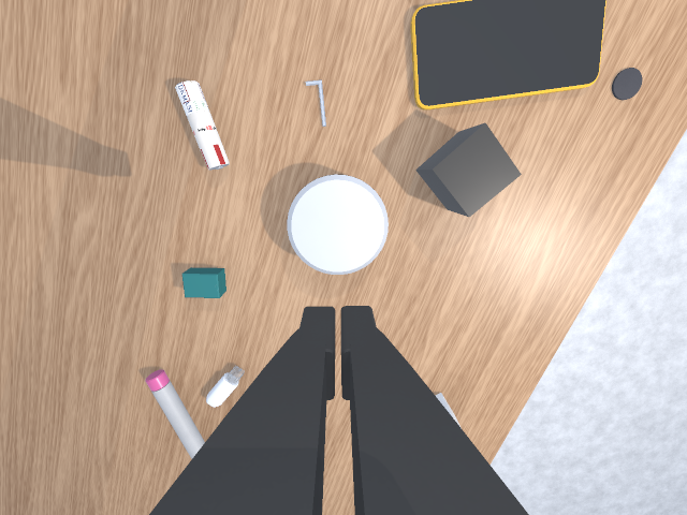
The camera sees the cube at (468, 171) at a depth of 222 mm.
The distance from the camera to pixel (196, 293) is 273 mm.
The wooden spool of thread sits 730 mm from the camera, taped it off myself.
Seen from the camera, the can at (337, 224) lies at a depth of 244 mm.
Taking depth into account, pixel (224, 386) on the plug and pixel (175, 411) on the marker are 61 mm apart.
